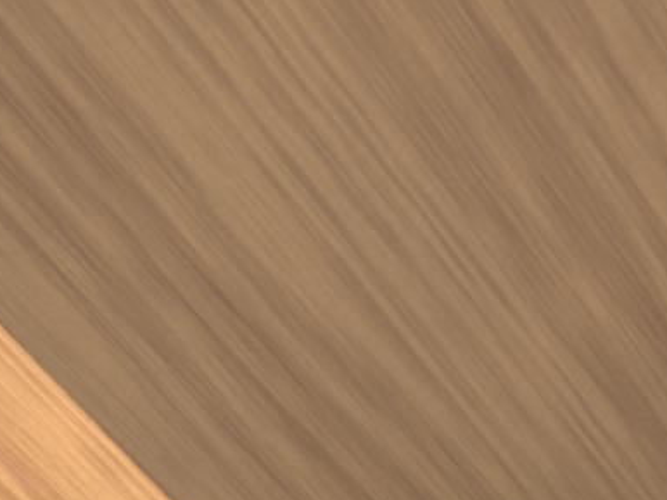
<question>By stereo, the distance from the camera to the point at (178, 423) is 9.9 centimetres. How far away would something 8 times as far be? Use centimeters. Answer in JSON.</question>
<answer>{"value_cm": 79.2}</answer>
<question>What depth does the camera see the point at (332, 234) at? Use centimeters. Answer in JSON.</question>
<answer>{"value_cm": 9.3}</answer>
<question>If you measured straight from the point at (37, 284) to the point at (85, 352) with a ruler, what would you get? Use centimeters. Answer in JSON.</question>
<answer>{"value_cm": 1.1}</answer>
